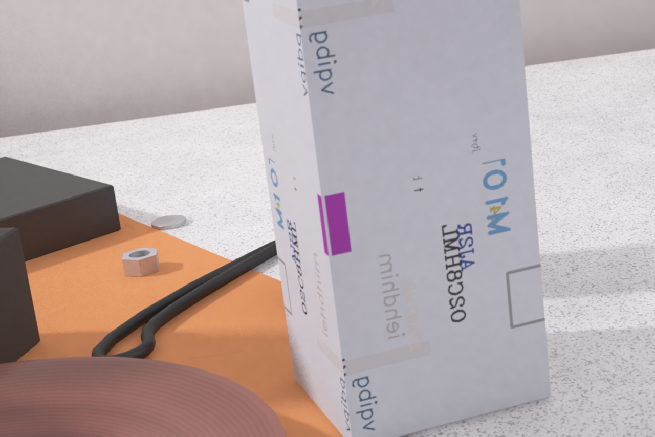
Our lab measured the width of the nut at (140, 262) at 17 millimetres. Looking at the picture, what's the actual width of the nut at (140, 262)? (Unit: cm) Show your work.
Physical span = 1.7 cm, as given
No estimate is needed, so the answer is 1.7 cm.
